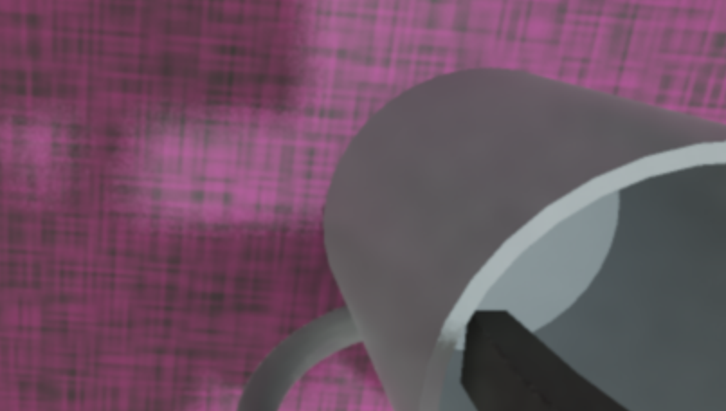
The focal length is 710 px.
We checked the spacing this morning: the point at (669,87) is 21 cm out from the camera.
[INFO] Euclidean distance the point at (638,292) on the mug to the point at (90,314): 15 cm
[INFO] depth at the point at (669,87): 21 cm
